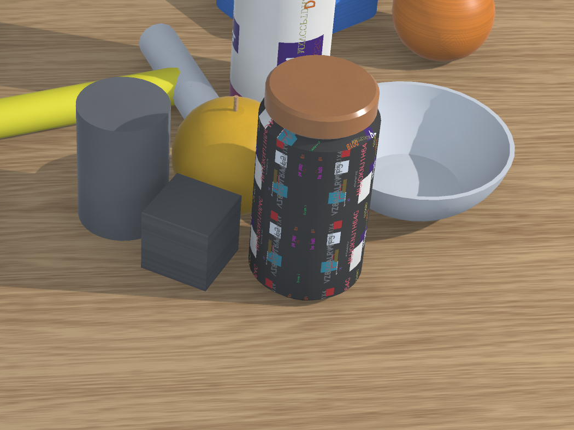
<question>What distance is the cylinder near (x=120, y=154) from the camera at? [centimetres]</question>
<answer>89.1 centimeters</answer>
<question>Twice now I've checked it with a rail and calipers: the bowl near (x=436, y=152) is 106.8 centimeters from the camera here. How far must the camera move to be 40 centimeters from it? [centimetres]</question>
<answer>66.8 centimeters</answer>
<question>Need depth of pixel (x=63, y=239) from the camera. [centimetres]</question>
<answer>98.5 centimeters</answer>
